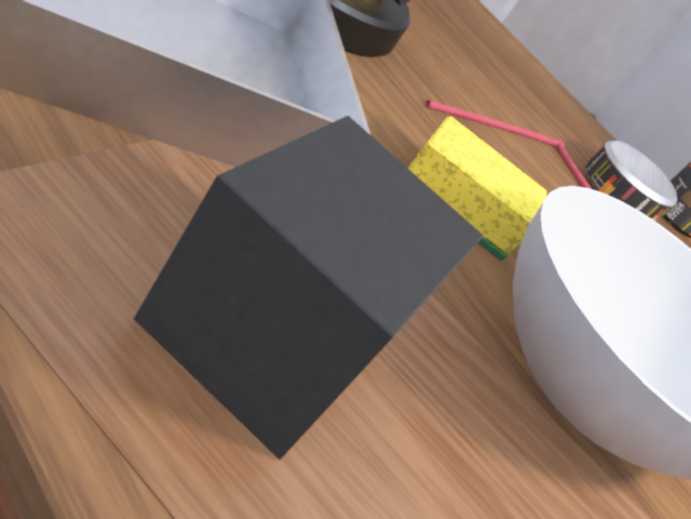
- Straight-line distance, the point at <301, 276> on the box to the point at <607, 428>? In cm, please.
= 19.9
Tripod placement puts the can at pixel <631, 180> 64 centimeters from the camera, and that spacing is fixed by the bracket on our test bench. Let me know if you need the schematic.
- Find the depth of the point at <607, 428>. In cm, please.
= 35.7
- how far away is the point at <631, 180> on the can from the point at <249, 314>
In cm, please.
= 46.9
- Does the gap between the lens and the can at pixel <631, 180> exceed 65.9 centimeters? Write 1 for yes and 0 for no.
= 0
